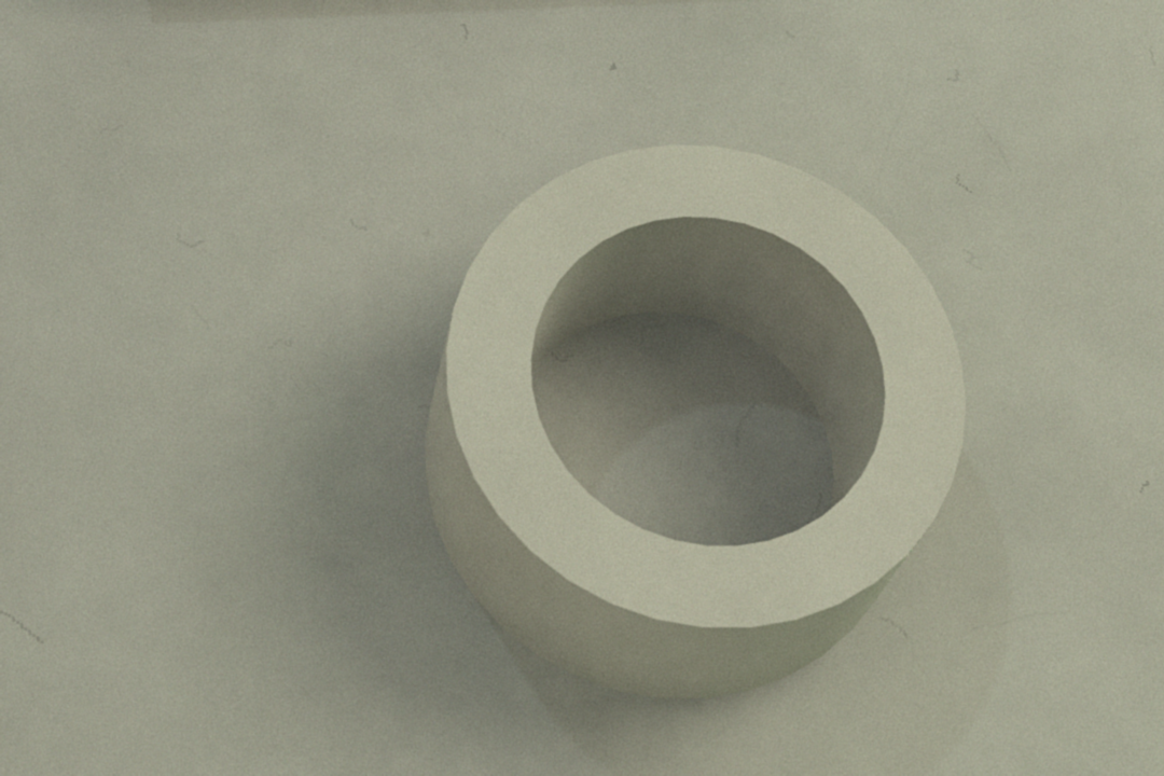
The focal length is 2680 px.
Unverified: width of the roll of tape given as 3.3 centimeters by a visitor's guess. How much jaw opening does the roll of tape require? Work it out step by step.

Distance ≈ 55.9 cm
Edge pixels: (472, 264), (894, 573)
Size in the image = √((894 - 472)² + (573 - 264)²) = 523 px
Real size = distance · size in the image / focal length = 55.9 · 523 / 2680 = 10.9 cm
